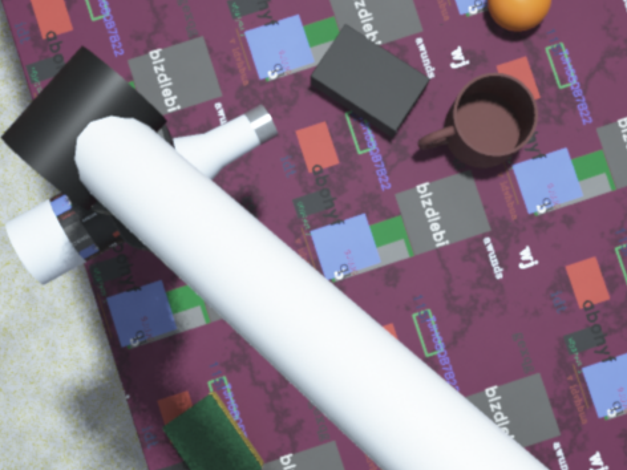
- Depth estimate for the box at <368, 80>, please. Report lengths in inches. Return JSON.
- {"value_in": 38.7}
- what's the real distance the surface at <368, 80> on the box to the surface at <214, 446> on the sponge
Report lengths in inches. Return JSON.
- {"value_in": 16.3}
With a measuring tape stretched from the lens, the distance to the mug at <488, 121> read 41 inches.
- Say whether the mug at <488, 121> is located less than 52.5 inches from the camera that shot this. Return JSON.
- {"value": true}
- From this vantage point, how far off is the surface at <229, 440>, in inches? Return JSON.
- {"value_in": 38.5}
